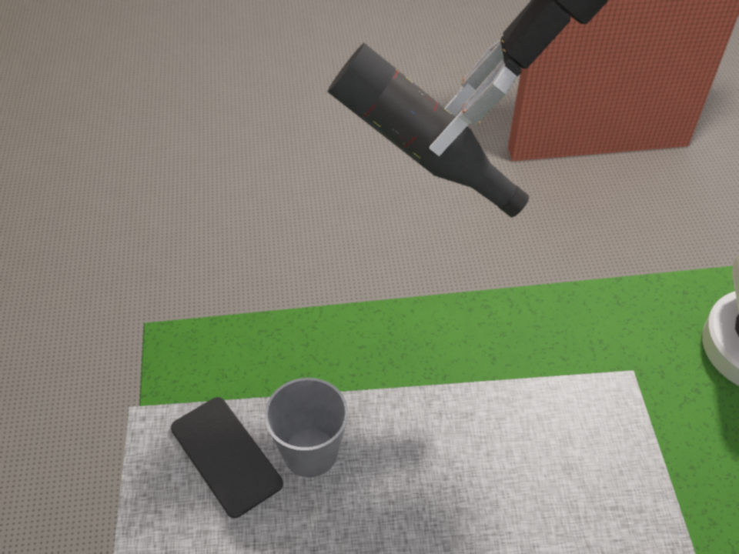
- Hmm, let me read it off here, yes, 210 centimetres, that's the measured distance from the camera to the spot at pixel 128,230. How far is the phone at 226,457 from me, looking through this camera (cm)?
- 93 centimetres
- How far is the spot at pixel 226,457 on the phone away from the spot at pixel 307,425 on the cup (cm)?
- 9 centimetres
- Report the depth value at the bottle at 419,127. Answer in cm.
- 82 centimetres
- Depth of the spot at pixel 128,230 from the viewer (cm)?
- 210 centimetres
